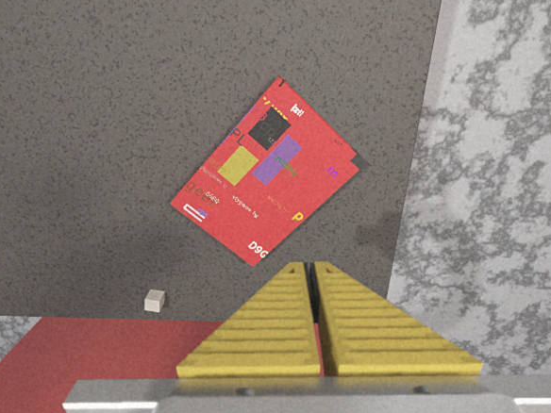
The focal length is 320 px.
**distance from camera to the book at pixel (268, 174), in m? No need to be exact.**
0.32 metres

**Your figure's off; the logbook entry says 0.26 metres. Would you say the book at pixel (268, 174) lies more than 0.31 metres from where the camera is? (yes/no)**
no

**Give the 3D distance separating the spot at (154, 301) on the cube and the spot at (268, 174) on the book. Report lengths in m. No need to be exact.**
0.18 metres

